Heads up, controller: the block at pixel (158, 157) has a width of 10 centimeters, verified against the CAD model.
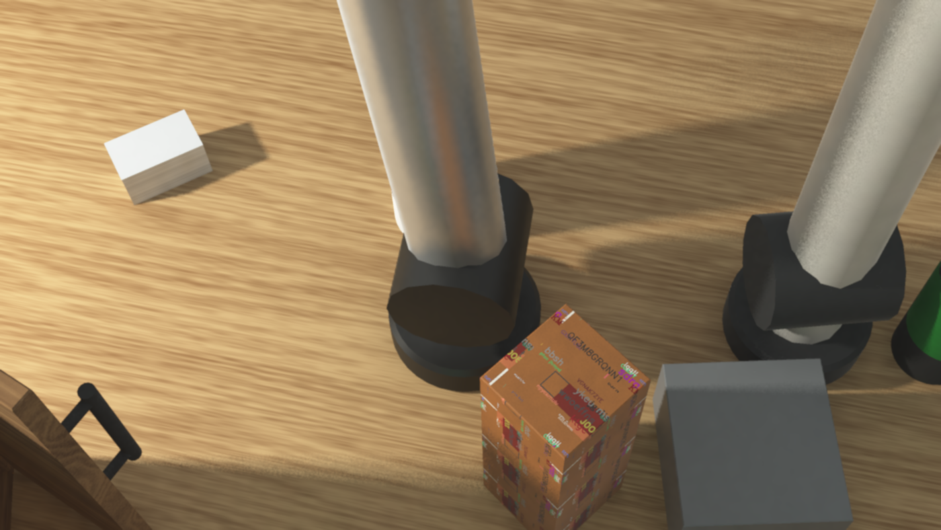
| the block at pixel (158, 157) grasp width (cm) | 10 |
